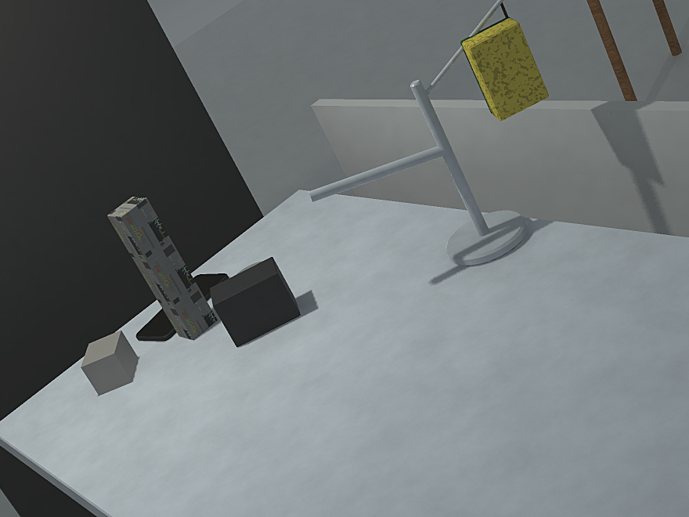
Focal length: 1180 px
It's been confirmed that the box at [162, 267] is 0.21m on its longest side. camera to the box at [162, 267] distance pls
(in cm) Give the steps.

True span = 21.0 cm, as given
Opposite edges: (124, 203), (202, 332)
Span in the image = sqrt((202 - 124)**2 + (332 - 203)**2) = 151 px
Distance = focal length * true span / span in the image = 1180 * 21.0 / 151 = 164.1 cm
